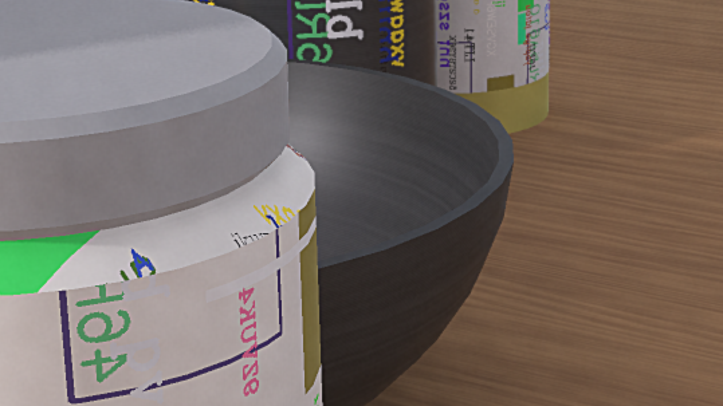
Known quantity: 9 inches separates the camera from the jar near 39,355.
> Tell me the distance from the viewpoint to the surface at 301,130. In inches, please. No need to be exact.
19
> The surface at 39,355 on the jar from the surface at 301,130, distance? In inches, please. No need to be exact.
10
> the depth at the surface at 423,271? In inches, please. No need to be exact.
14
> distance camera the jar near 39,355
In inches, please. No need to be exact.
9
